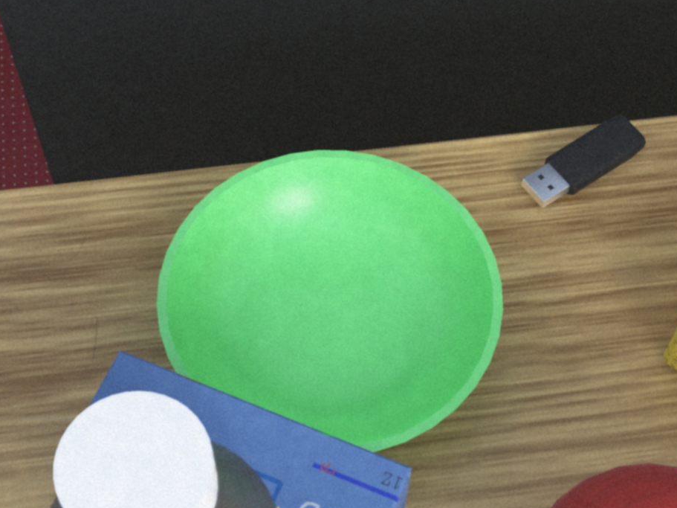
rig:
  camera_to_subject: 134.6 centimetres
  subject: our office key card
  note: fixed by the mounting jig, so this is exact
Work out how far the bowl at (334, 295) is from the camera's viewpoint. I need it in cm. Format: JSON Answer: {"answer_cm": 45.1}
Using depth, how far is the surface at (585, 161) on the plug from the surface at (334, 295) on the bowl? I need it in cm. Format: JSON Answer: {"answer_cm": 10.3}
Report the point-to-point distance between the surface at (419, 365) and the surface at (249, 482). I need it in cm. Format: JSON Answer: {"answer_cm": 15.4}
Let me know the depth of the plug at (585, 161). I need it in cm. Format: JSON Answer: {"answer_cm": 47.4}
